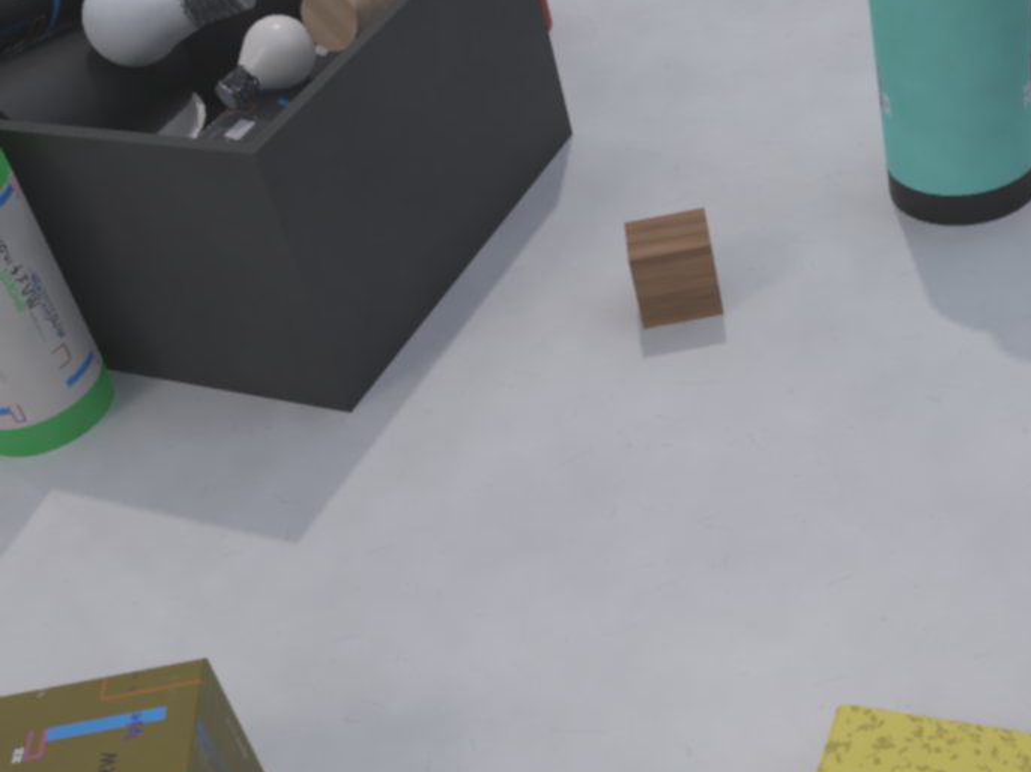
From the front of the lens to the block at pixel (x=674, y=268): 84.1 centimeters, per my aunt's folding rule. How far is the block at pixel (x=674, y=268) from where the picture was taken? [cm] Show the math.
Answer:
Distance from the camera ≈ 84.1 cm (from the question)
There's nothing to calculate: the depth is 84.1 cm.
